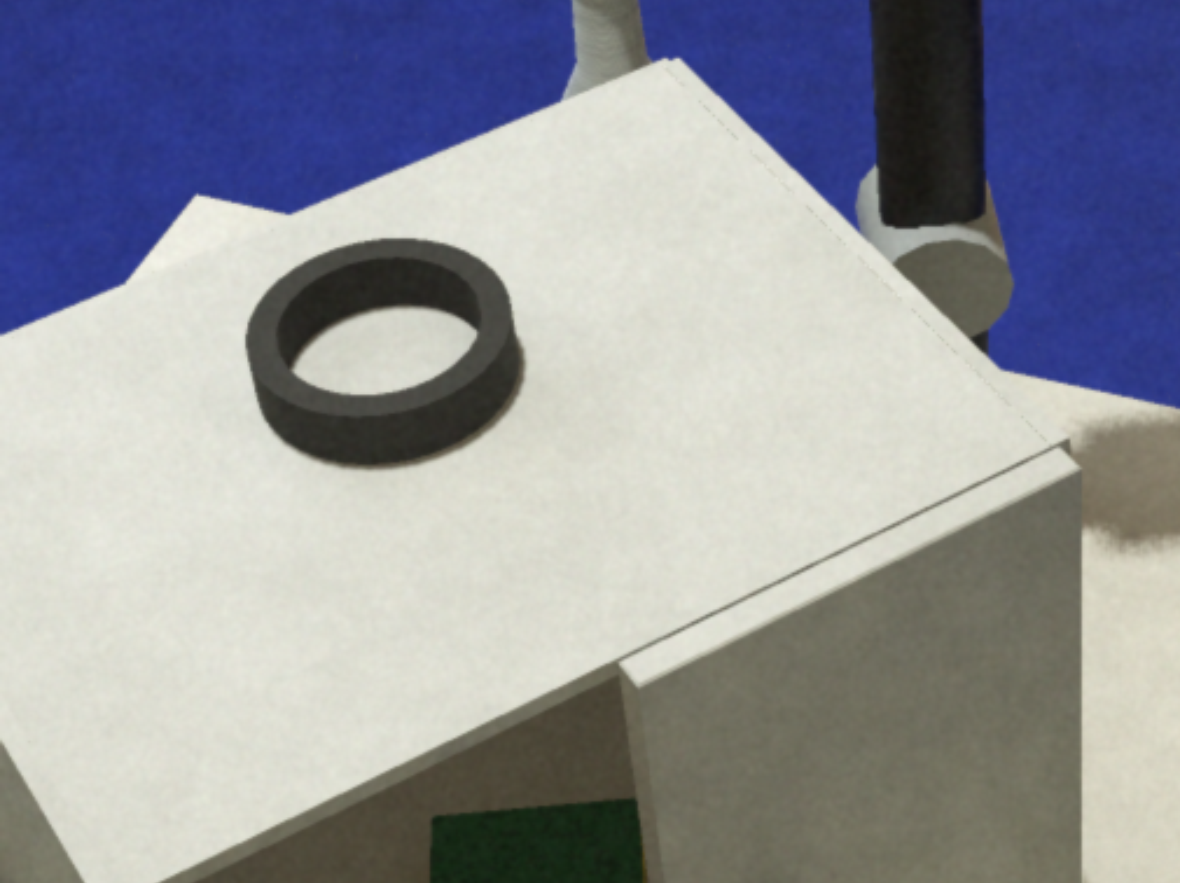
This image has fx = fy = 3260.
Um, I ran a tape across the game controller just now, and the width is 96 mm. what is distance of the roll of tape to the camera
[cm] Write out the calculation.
True size: about 9.6 cm
Edge pixels: (252, 373), (512, 329)
Apparent size = sqrt((512 - 252)^2 + (373 - 329)^2) = 264 px
Distance from the camera = focal length * true size / apparent size = 3260 * 9.6 / 264 = 118.5 cm
